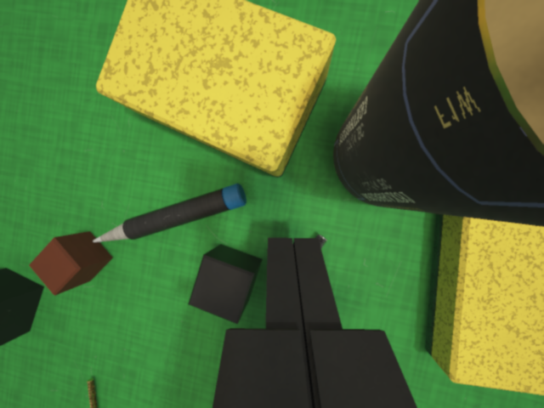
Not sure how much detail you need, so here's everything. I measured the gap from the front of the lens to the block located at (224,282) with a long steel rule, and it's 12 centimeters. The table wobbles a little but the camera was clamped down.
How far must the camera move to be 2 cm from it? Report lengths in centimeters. 10 cm
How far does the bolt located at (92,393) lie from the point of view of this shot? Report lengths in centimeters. approximately 16.2 cm
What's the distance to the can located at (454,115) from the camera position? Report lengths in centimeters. approximately 3.4 cm
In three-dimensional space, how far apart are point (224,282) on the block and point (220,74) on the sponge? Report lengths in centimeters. approximately 10.7 cm
